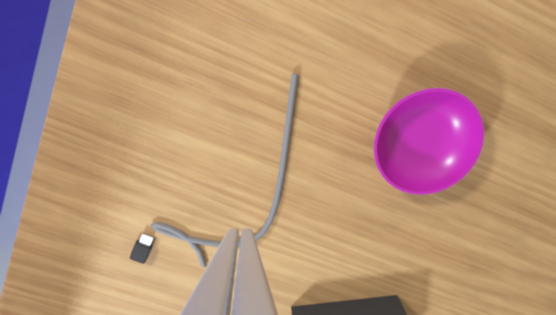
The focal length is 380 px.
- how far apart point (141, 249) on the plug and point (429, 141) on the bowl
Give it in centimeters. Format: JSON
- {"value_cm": 32.2}
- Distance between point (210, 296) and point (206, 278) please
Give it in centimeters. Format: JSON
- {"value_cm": 0.7}
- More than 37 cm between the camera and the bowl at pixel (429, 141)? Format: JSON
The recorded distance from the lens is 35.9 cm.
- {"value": false}
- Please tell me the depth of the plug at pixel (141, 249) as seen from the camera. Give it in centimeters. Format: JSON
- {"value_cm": 37.7}
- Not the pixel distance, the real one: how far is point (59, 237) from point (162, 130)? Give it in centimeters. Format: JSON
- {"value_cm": 15.5}
